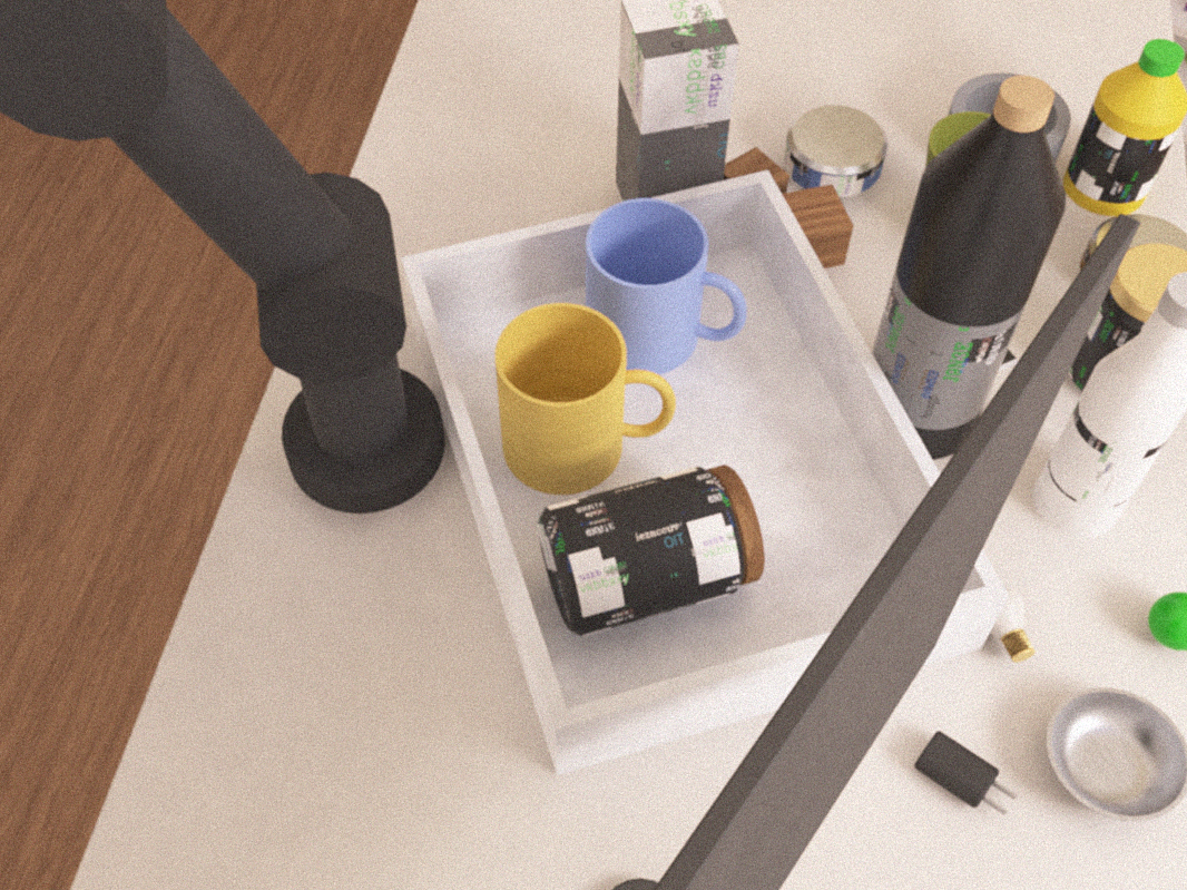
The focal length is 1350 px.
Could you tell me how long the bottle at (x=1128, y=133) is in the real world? 15 centimetres
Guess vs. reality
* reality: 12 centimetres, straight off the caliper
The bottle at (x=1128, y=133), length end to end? 12 centimetres
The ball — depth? 70.4 centimetres
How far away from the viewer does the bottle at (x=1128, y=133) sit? 85 centimetres
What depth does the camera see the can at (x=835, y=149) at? 91 centimetres
